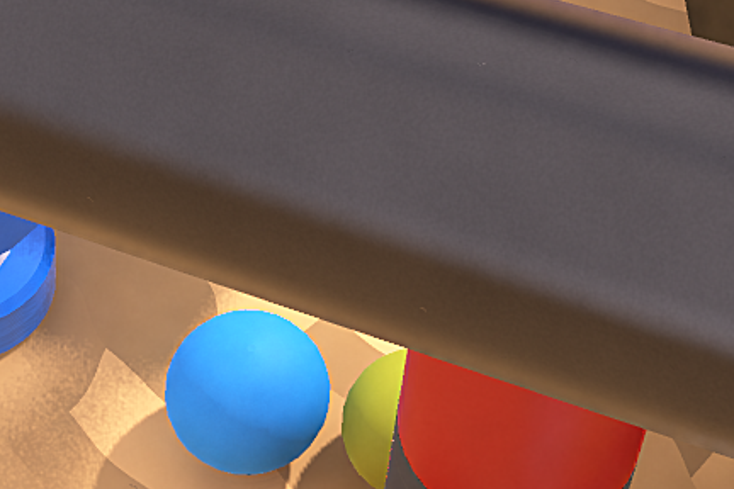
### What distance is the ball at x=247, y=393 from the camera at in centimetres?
approximately 113.2 centimetres

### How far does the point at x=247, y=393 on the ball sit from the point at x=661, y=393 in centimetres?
approximately 64.6 centimetres

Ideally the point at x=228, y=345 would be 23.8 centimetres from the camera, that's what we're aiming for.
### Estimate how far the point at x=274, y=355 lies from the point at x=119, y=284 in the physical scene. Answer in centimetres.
approximately 11.8 centimetres

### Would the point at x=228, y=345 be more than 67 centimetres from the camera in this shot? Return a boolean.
true

